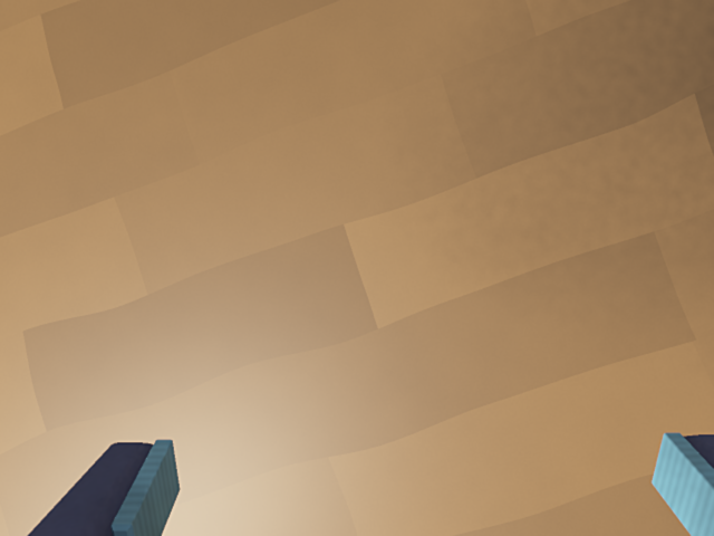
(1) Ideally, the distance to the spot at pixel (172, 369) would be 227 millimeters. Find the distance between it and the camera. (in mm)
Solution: 199 millimeters, roughly.
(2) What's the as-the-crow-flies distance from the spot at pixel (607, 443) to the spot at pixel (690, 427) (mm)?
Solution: Somewhere around 28 millimeters.
